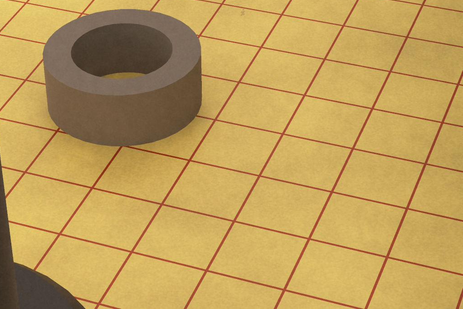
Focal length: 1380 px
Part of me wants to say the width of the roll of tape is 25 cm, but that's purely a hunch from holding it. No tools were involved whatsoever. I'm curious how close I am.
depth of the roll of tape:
41 cm
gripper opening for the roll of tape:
5 cm
